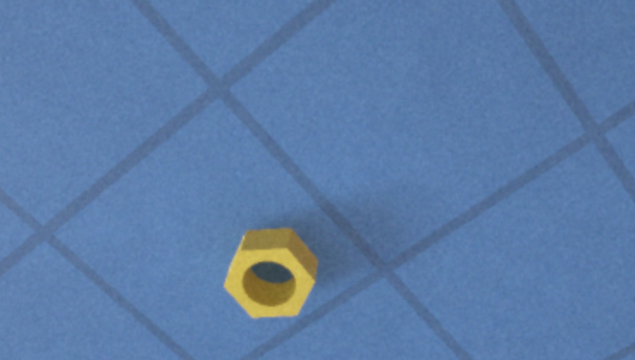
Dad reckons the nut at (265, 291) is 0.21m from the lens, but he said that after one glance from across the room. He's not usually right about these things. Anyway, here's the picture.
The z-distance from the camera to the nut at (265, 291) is 0.16m.
